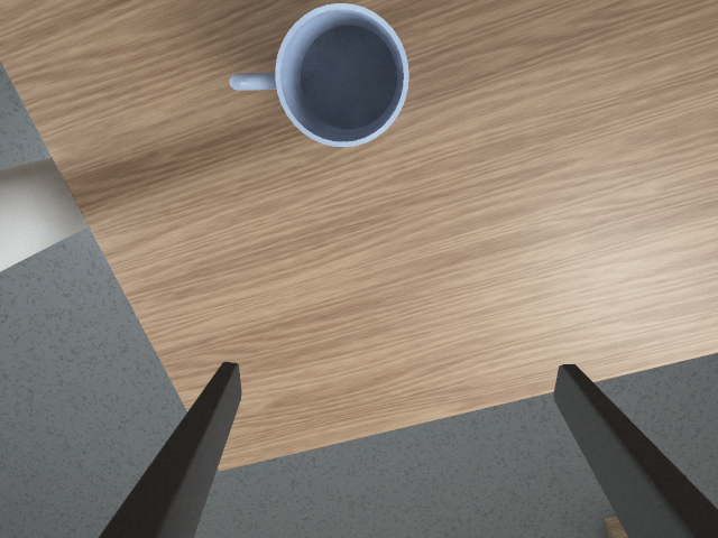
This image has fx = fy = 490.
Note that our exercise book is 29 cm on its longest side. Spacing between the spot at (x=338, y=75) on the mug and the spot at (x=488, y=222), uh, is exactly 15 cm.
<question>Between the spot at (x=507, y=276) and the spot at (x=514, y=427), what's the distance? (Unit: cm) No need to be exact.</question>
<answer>103 cm</answer>
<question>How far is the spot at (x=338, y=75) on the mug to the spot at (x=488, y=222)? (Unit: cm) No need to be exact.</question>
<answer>15 cm</answer>
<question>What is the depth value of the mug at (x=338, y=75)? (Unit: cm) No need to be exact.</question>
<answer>33 cm</answer>
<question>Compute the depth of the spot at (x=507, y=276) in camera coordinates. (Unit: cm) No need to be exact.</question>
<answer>38 cm</answer>
